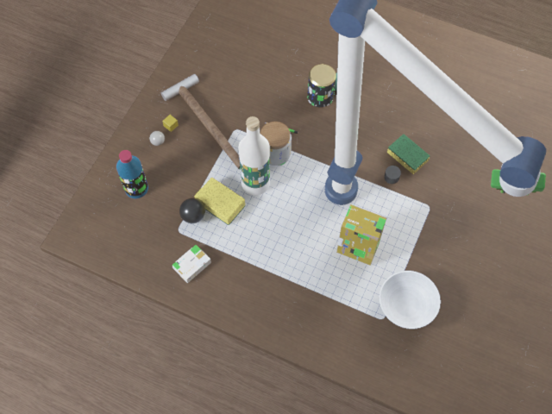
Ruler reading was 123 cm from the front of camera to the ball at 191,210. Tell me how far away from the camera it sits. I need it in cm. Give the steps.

Distance from the camera ~ 123.0 cm, as given
Answer: 123.0 cm
